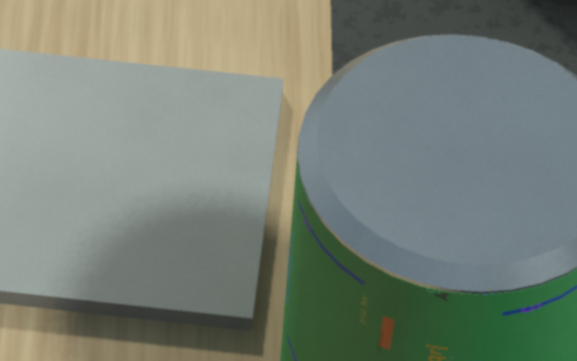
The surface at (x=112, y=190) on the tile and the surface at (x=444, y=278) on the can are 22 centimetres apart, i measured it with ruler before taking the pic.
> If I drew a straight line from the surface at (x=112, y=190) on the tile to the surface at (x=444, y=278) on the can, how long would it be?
22 centimetres
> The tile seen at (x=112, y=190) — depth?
78.6 centimetres
